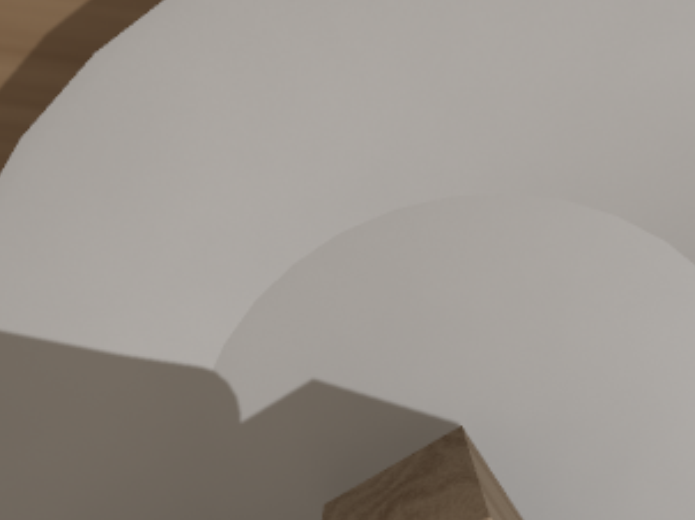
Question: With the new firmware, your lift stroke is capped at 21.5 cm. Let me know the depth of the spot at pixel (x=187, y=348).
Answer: Somewhere near 12.2 cm.

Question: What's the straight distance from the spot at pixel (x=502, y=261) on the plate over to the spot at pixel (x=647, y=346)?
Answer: 3.4 cm or so.

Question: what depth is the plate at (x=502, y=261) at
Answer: 11.8 cm or so.

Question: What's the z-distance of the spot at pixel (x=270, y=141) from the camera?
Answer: 11 cm.

